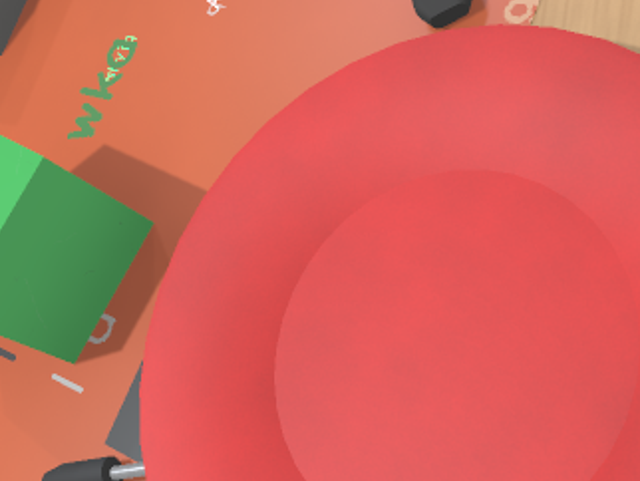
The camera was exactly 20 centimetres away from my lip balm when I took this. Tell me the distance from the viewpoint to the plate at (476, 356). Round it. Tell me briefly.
The camera is 26 centimetres from the plate at (476, 356).
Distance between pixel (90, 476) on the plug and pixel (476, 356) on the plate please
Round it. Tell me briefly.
Somewhere around 12 centimetres.
